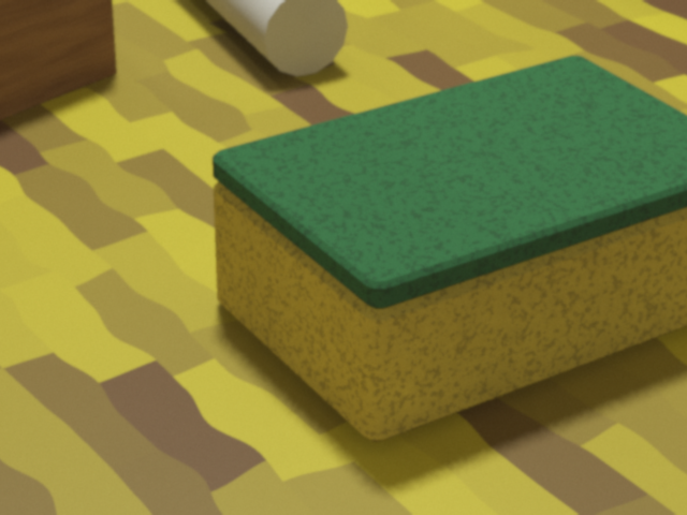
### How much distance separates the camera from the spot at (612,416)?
~36 cm

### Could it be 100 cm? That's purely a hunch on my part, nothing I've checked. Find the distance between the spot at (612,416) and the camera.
~36 cm

